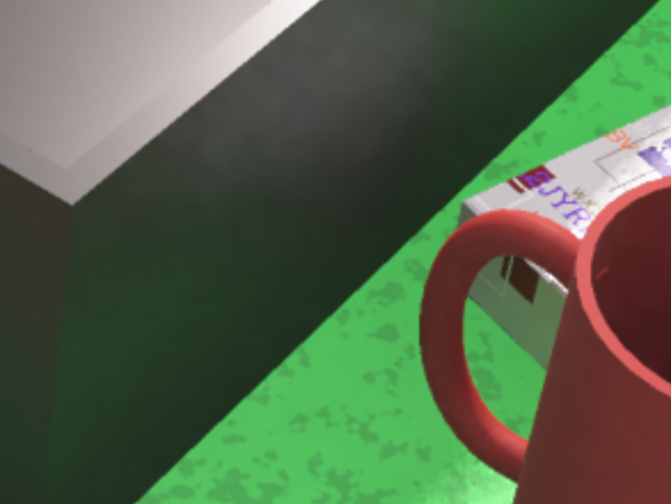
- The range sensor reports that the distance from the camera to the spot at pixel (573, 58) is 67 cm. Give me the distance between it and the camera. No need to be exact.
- 67 cm
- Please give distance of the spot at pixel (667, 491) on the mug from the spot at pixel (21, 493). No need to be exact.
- 12 cm
